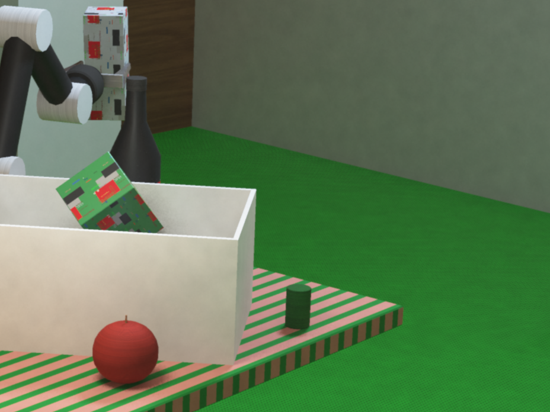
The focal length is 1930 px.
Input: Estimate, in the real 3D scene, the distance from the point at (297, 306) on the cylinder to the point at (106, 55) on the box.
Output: 3 feet
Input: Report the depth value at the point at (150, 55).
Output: 21.6 feet
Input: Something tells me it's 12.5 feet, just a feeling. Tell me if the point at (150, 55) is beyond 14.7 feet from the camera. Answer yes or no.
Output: Yes
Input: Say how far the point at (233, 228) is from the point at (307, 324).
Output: 0.6 feet
